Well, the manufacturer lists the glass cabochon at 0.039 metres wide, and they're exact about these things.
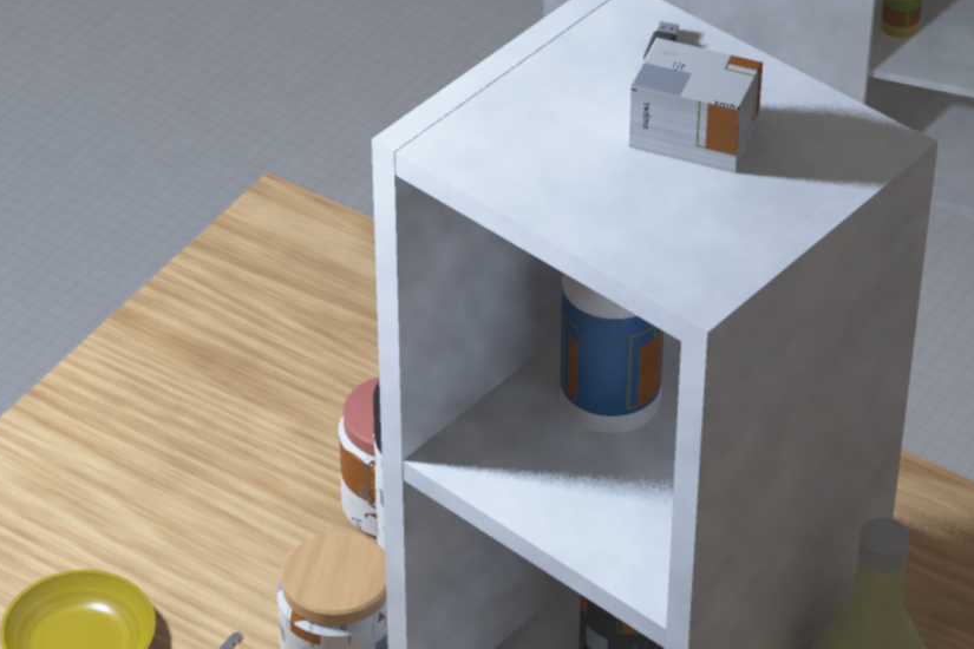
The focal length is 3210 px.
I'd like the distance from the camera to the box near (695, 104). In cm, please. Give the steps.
True size: about 7.7 cm
Edge pixels: (631, 90), (758, 119)
Size in the image = sqrt((758 - 631)^2 + (119 - 90)^2) = 130 px
Distance from the camera = focal length * true size / size in the image = 3210 * 7.7 / 130 = 190.1 cm
